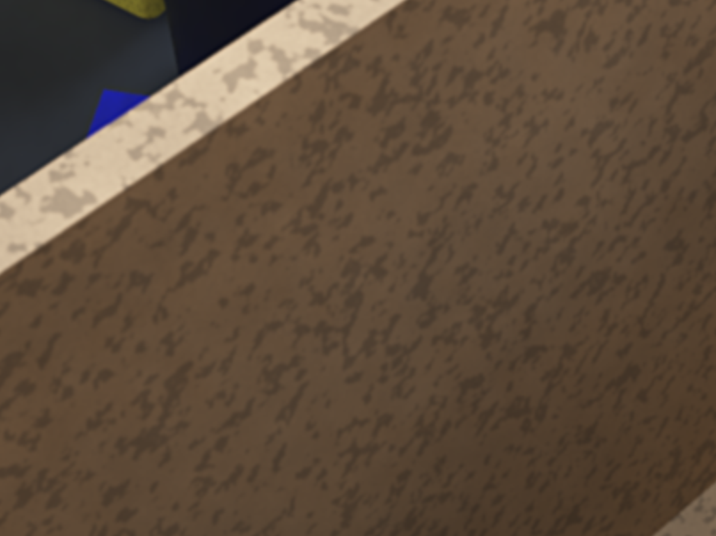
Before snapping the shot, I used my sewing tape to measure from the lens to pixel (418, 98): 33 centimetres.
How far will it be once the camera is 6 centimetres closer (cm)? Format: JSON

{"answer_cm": 27}

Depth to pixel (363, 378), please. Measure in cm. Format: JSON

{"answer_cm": 36.1}

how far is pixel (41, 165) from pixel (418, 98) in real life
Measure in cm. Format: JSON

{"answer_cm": 21.2}

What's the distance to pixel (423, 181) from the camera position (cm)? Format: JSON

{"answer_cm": 34.3}

